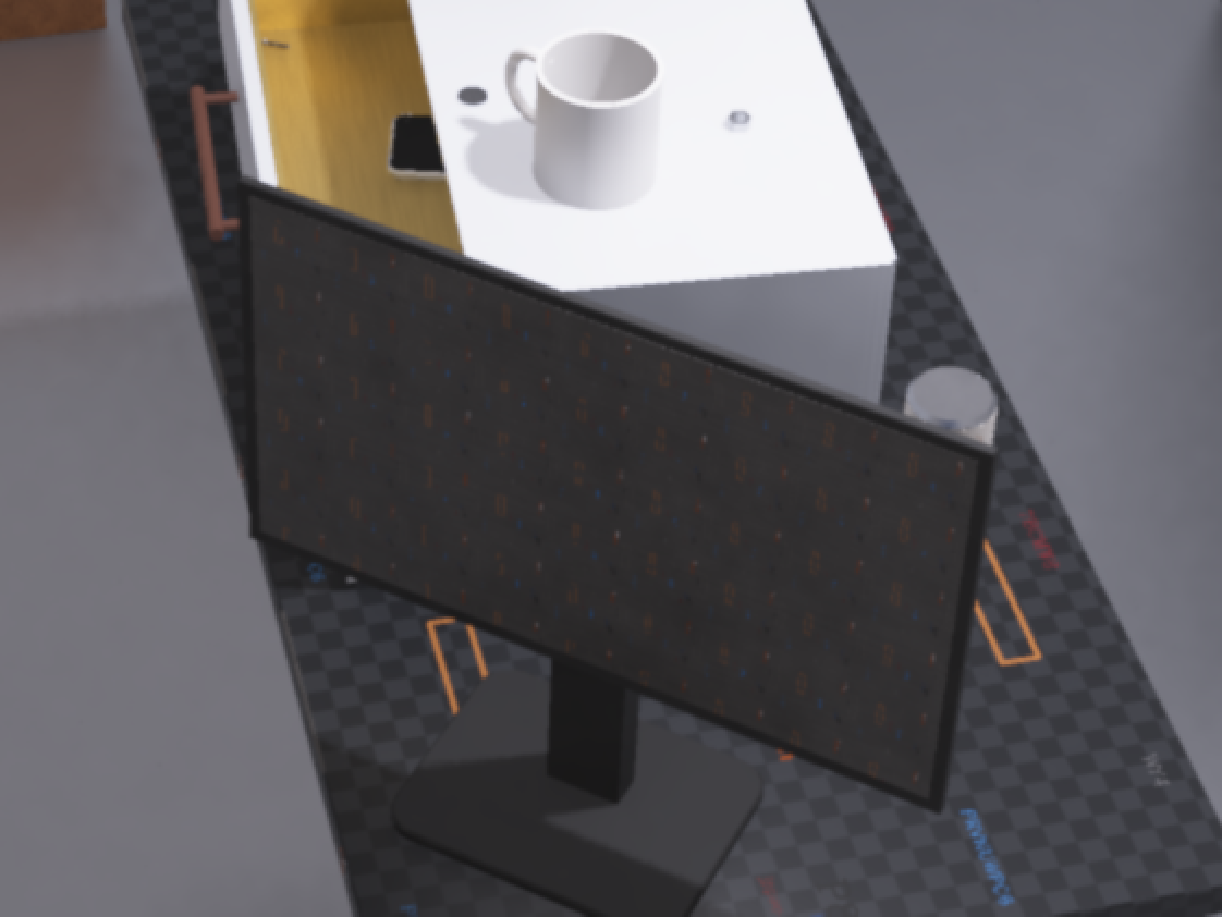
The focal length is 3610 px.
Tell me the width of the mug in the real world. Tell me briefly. The span of the mug from edge to edge is 0.3 ft.
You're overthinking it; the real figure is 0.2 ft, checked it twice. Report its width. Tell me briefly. Width-wise, the mug comes in at 0.2 ft.
